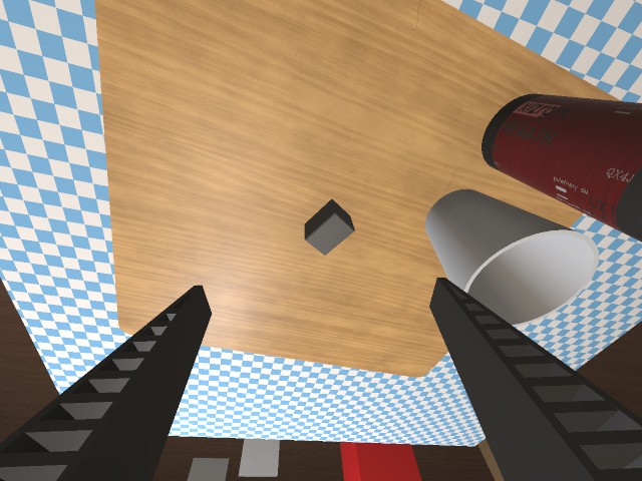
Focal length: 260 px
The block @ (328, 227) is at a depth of 22 cm.
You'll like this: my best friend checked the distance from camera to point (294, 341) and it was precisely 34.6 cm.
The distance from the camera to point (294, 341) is 34.6 cm.
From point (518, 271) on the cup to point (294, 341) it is 26.1 cm.
